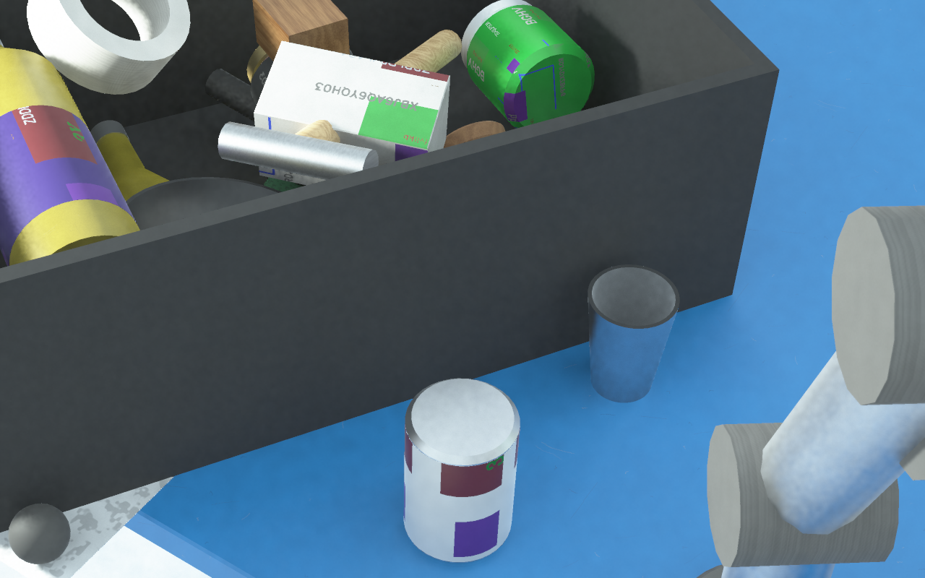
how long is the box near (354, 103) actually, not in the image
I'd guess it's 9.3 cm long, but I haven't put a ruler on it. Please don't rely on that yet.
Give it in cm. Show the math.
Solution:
Depth ~ 115.7 cm
Edges: (263, 89), (446, 127)
Apparent span = sqrt((446 - 263)**2 + (127 - 89)**2) = 187 px
Focal length ~ 1600 px
Actual span = depth * apparent span / focal length = 115.7 * 187 / 1600 = 13.5 cm
